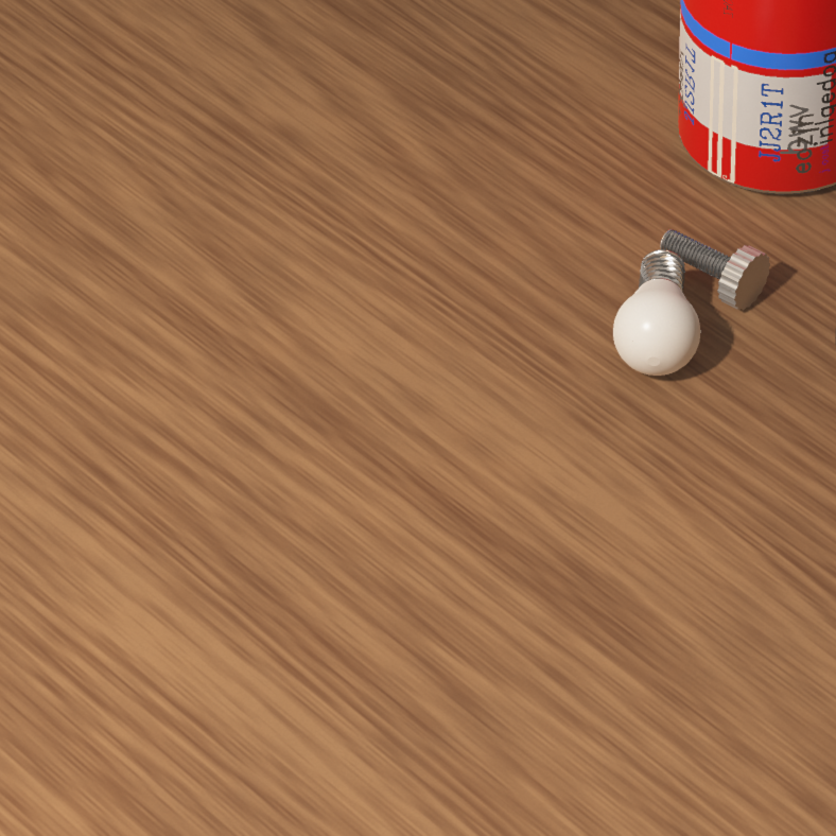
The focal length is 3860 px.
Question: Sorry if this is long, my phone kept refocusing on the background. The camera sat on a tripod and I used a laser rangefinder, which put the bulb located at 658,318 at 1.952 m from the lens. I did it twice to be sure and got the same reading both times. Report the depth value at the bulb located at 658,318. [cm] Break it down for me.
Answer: Distance from the camera ≈ 195.2 cm (from the question)
So the depth is 195.2 cm.
